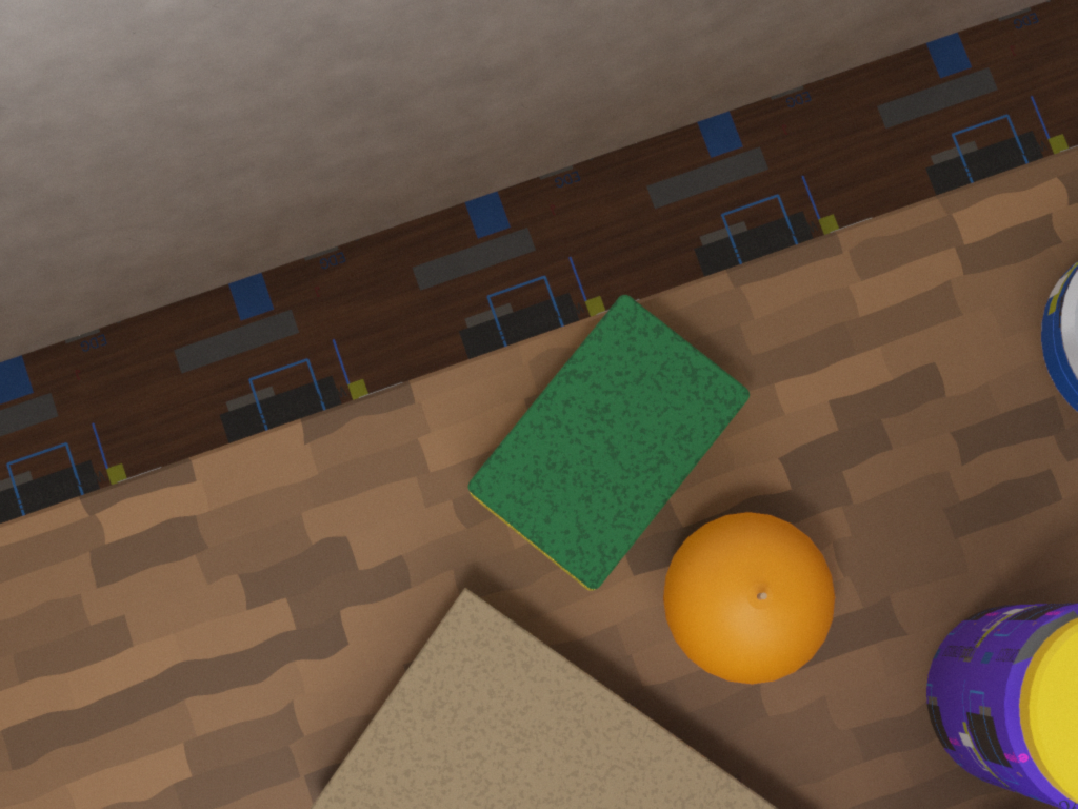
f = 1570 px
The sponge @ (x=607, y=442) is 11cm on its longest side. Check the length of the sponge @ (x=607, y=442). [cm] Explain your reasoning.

True size ≈ 11.0 cm (as stated)
There's nothing to calculate: the length is 11.0 cm.
